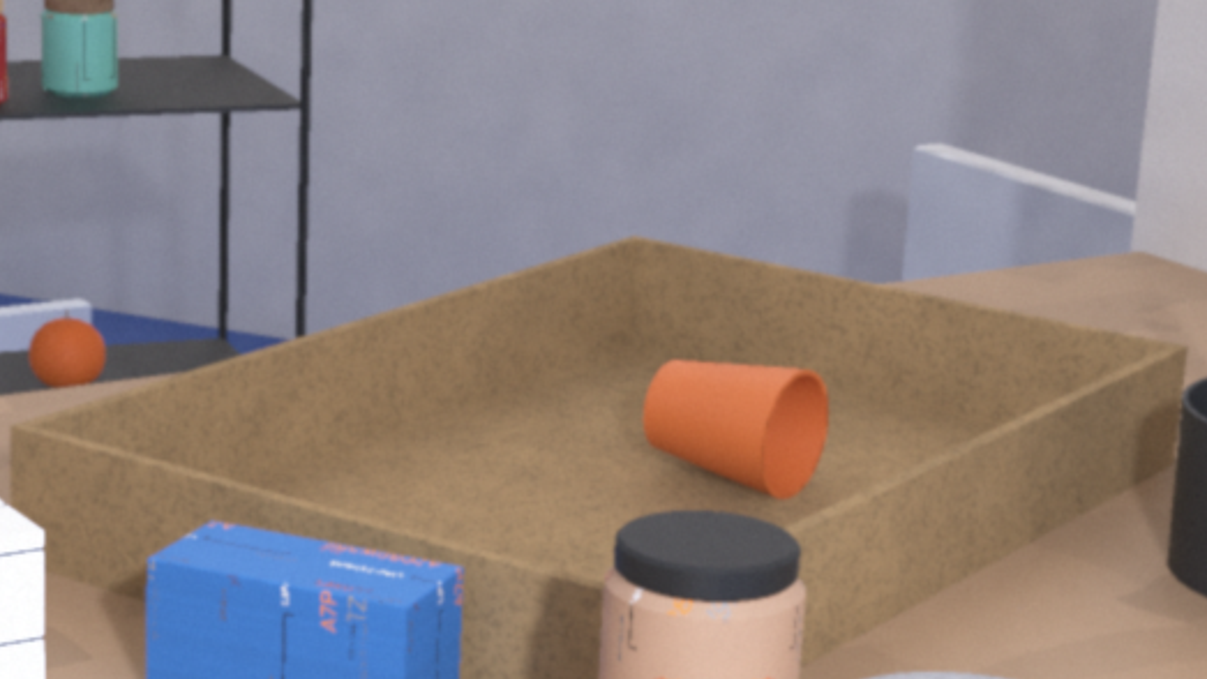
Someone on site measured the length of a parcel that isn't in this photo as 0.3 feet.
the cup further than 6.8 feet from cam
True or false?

False.

